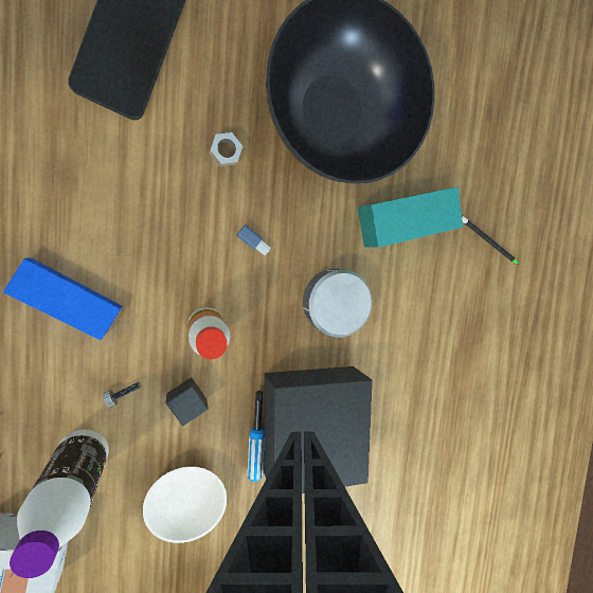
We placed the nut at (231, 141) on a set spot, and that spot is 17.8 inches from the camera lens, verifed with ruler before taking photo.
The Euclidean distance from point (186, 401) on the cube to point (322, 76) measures 16.4 inches.
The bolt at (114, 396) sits 17.9 inches from the camera.
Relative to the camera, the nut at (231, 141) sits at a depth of 17.8 inches.
